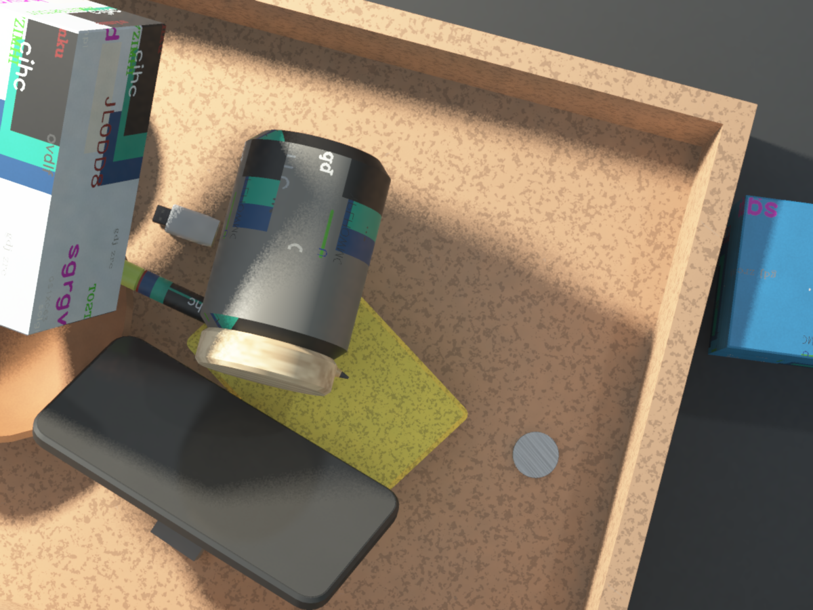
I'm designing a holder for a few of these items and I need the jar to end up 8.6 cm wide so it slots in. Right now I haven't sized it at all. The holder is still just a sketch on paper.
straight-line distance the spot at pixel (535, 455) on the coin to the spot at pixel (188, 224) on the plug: 18.6 cm
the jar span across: 6.3 cm
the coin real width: 2.1 cm
